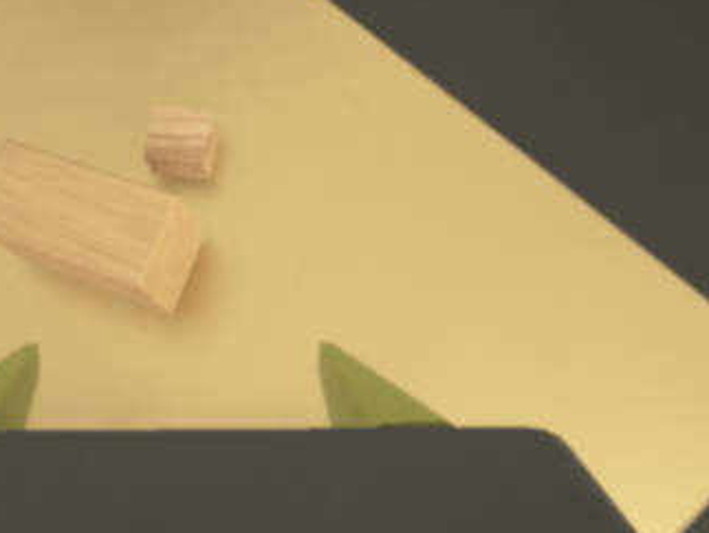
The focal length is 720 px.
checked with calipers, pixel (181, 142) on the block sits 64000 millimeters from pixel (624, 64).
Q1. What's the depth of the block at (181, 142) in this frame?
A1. 309 millimeters

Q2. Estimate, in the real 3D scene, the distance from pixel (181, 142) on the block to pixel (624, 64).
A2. 64000 millimeters can't be right. It looks like about 1183 millimeters.

